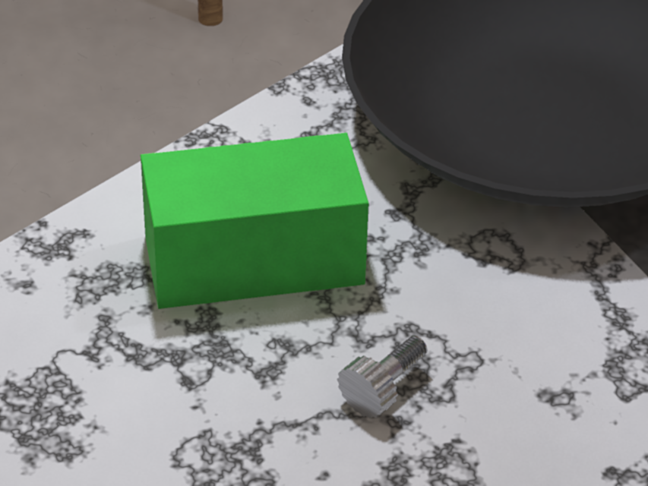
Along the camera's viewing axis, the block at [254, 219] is 64.1 centimeters out.
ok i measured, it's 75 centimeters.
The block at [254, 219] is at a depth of 75 centimeters.
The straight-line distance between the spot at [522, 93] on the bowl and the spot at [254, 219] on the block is 17.8 centimeters.
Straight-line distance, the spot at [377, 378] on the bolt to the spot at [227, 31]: 183.8 centimeters.
